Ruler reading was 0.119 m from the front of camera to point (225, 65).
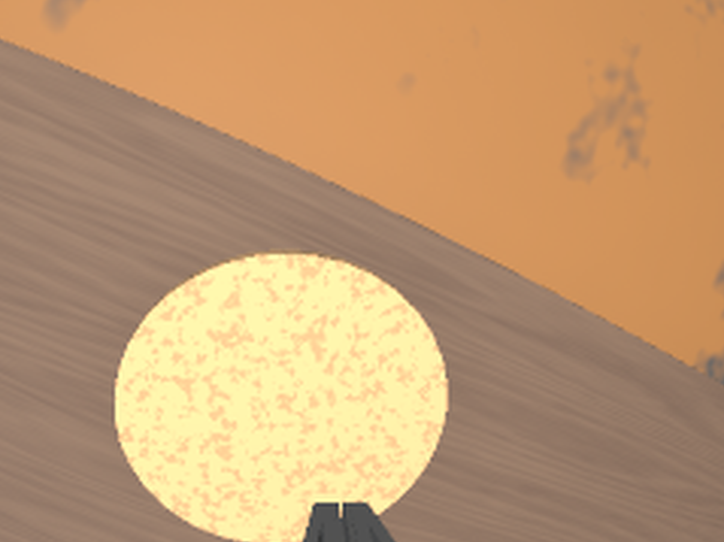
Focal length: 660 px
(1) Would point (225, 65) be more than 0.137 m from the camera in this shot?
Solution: No
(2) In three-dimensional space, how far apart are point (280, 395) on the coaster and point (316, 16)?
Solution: Measured in 3D, the distance from point (280, 395) on the coaster to point (316, 16) is 0.077 m.
